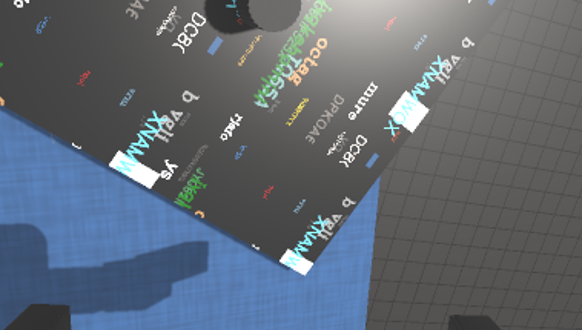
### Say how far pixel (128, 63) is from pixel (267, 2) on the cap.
Estimated: 0.053 metres.

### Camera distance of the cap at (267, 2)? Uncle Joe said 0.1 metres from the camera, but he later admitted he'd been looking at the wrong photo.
It's 0.162 metres away.

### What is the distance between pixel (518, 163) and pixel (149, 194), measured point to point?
Straight line: 0.176 metres.

